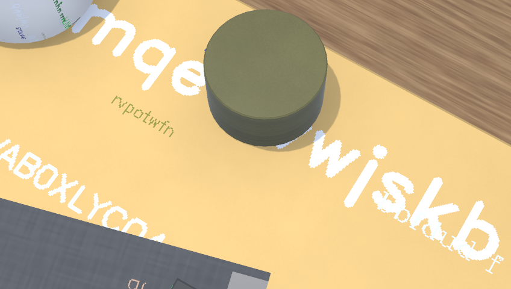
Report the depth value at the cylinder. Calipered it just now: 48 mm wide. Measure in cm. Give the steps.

True size: about 4.8 cm (given)
Edge pixels: (204, 77), (326, 77)
Size in the image = 326 - 204 = 122 px
Focal length: about 890 px
Distance = focal length * true size / size in the image = 890 * 4.8 / 122 = 35.0 cm
